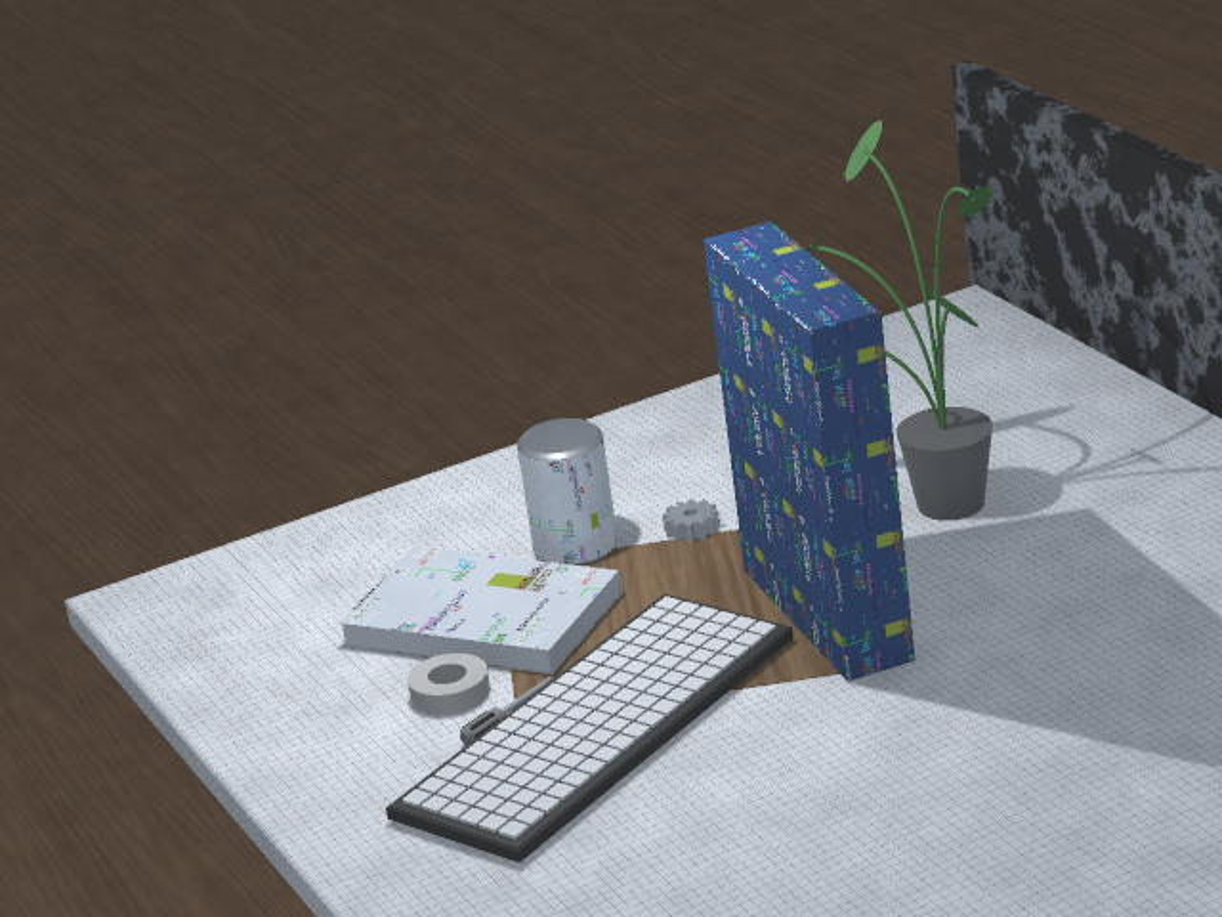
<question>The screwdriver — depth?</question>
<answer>About 2.58 m</answer>
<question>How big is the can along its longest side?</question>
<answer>About 0.13 m</answer>
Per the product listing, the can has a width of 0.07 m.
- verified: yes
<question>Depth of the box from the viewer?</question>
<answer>About 2.45 m</answer>
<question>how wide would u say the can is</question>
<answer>0.07 m</answer>
